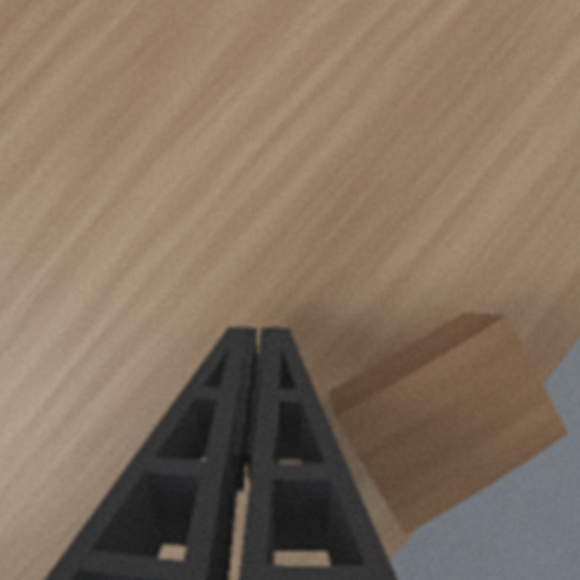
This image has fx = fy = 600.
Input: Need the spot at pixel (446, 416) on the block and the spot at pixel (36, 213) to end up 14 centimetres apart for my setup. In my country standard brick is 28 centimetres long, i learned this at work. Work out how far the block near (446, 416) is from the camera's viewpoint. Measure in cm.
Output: approx. 12 centimetres
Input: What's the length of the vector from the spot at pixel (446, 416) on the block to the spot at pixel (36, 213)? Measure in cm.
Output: approx. 12 centimetres
